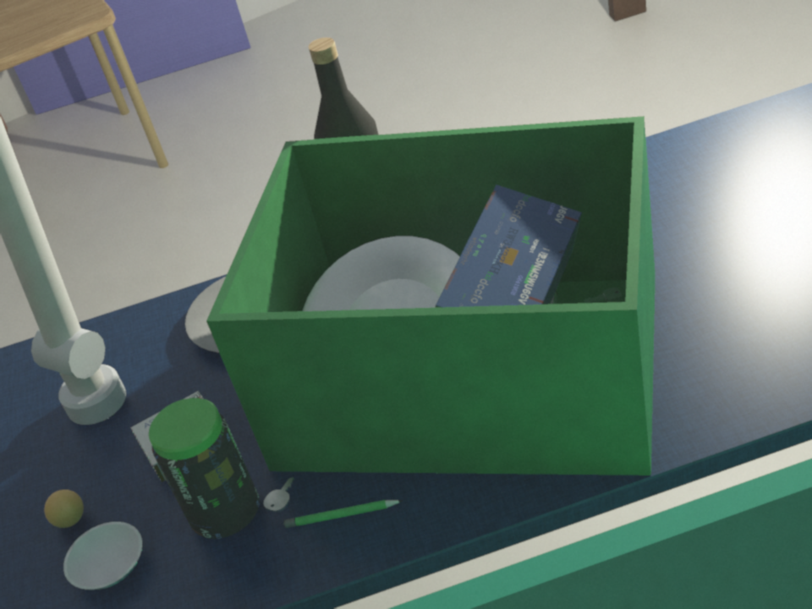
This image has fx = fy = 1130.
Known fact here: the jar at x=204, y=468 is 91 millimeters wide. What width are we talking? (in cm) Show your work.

Actual size = 9.1 cm (given)
Answer: 9.1 cm
